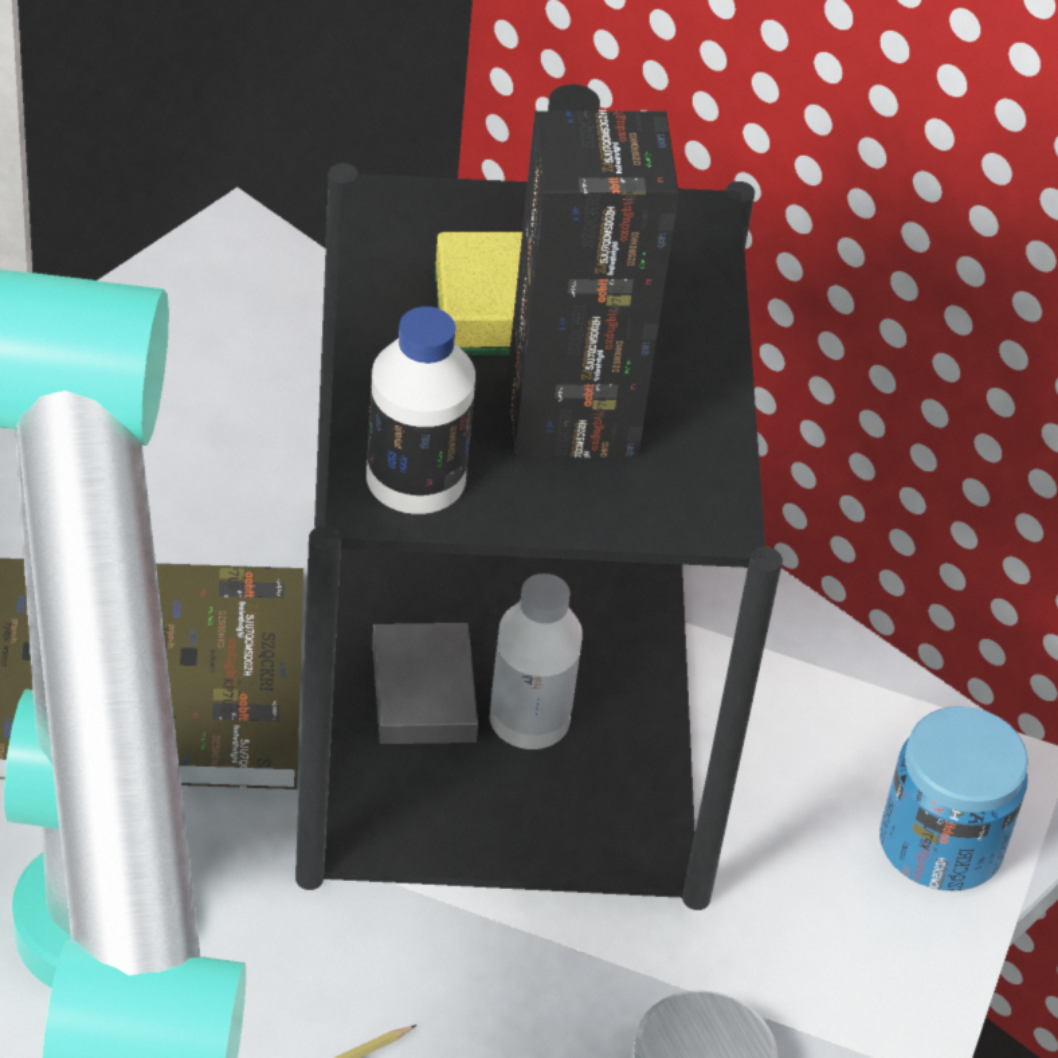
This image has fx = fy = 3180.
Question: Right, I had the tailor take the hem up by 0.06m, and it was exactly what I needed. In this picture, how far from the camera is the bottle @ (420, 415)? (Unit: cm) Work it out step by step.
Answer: Actual size ≈ 5.4 cm
Edge pixels: (371, 406), (471, 414)
Apparent size = sqrt((471 - 371)^2 + (414 - 406)^2) = 100 px
Distance = focal length * actual size / apparent size = 3180 * 5.4 / 100 = 171.7 cm
